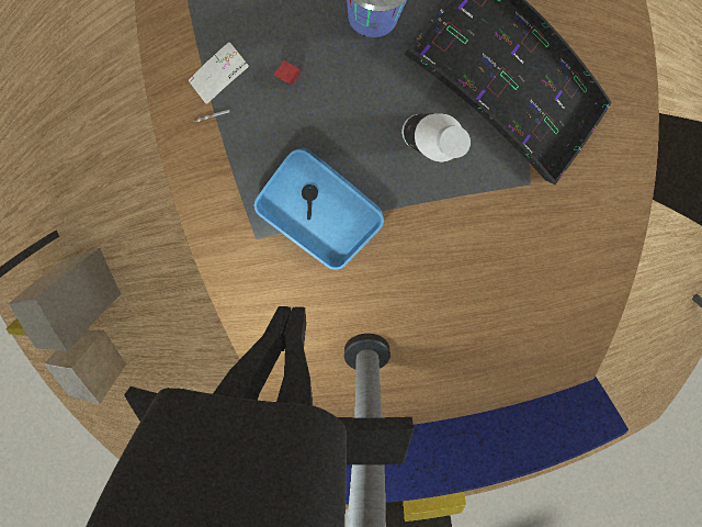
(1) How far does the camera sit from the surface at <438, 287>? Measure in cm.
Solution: 51 cm
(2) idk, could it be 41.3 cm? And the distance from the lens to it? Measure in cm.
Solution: 51 cm
